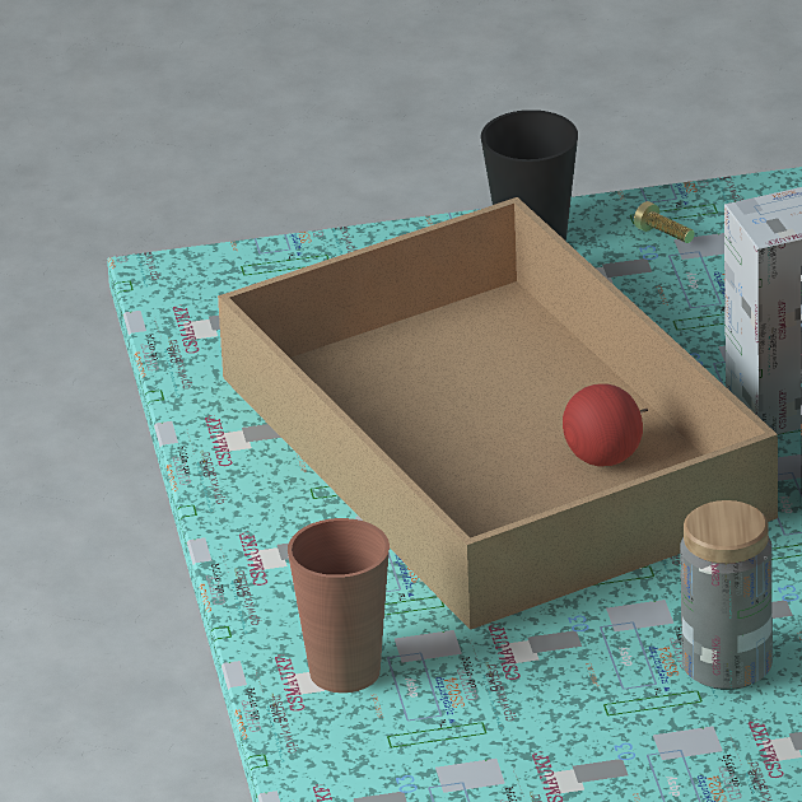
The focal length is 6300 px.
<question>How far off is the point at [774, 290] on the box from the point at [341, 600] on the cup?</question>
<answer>0.45 metres</answer>
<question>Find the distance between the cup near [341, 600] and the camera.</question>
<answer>4.41 metres</answer>
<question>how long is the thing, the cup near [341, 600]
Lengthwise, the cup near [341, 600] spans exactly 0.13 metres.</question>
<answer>0.13 metres</answer>
